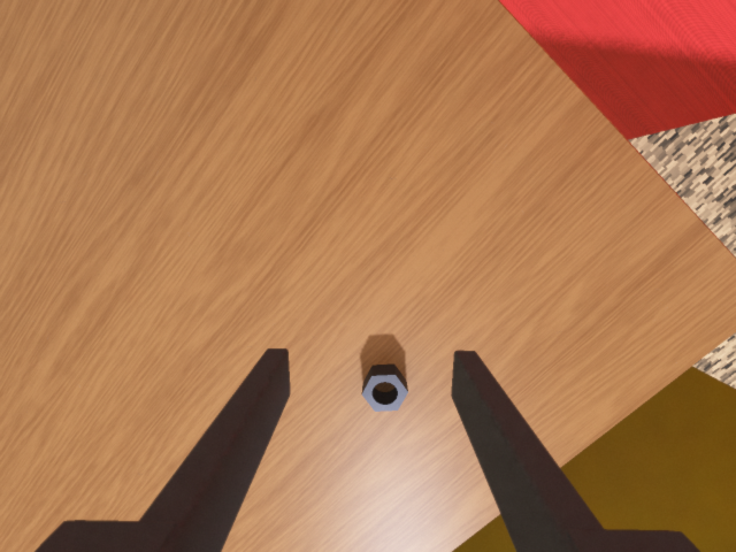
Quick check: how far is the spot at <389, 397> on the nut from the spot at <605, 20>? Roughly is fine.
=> 24 inches.
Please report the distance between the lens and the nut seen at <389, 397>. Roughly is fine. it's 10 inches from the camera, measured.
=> 10 inches.
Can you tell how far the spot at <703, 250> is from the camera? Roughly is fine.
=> 9 inches.
